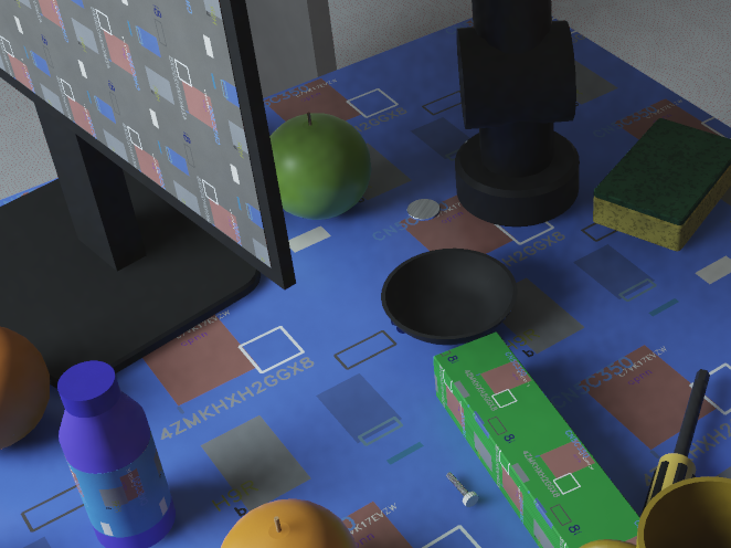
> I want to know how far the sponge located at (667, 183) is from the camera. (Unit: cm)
93
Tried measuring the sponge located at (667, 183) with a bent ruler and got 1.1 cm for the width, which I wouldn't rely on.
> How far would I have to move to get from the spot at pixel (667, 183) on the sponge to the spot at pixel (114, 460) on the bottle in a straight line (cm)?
45.5
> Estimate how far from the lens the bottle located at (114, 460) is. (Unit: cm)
67.1
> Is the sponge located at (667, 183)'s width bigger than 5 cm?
yes
